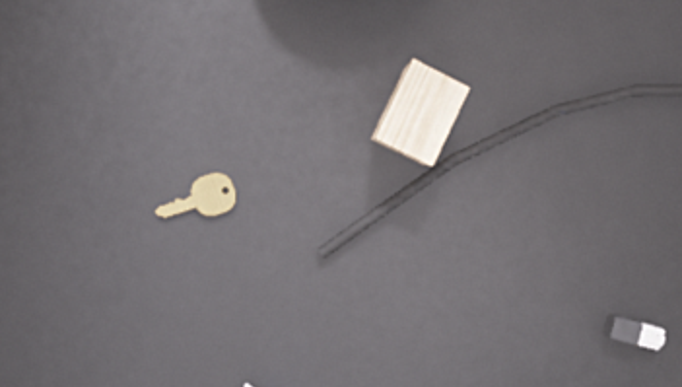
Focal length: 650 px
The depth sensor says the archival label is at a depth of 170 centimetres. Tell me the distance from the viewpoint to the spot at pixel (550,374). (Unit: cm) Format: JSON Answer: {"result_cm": 36.1}
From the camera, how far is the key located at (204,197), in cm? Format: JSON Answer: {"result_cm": 34.9}
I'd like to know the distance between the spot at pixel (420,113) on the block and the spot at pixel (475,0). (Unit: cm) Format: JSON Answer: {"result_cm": 8.1}
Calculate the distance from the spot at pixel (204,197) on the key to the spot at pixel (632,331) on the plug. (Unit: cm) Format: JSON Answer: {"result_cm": 24.7}
